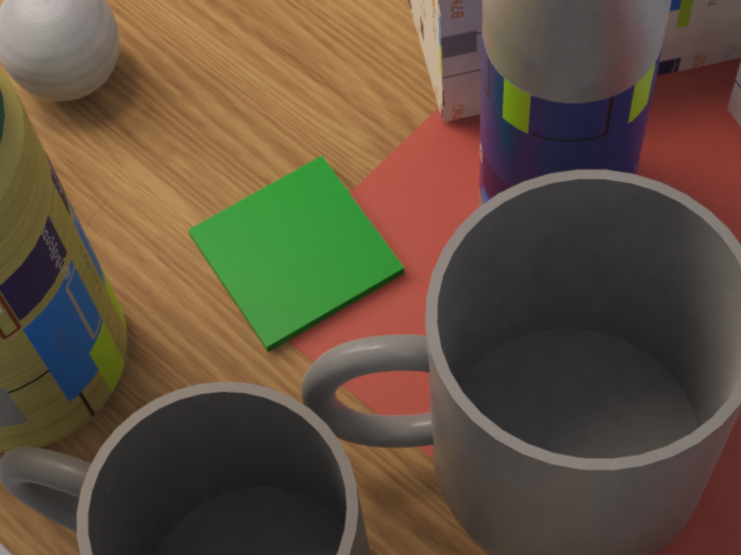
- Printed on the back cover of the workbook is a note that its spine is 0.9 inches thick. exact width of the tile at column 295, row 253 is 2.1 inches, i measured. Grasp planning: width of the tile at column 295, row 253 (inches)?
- 2.1 inches
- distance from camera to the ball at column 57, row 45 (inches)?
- 18.2 inches
